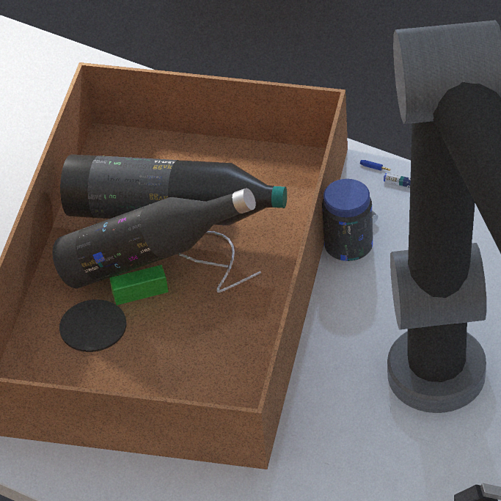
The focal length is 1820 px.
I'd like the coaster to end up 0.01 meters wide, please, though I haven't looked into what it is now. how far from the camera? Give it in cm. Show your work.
Actual span ≈ 9.1 cm
Endpoints: (59, 325), (125, 325)
Span in the image = 125 - 59 = 66 px
Depth = focal length * actual span / span in the image = 1820 * 9.1 / 66 = 250.9 cm
